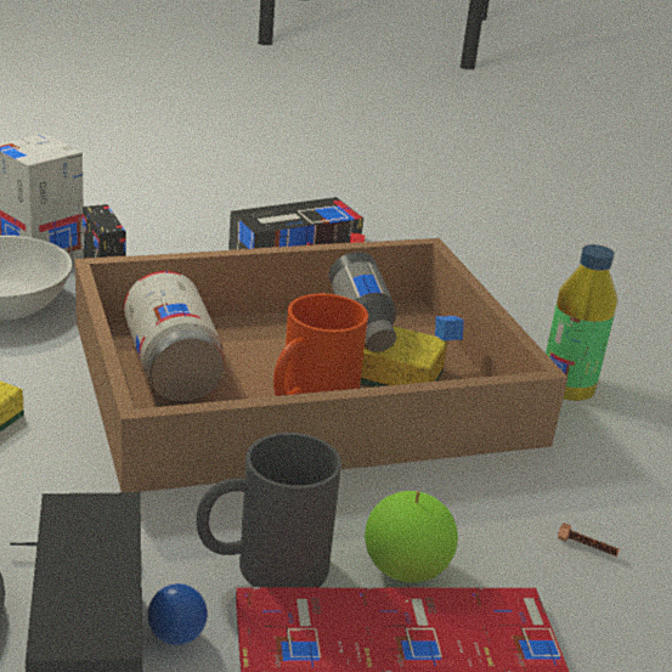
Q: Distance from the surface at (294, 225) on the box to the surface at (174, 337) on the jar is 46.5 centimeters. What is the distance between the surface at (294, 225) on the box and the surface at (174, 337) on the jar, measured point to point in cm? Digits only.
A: 46.5
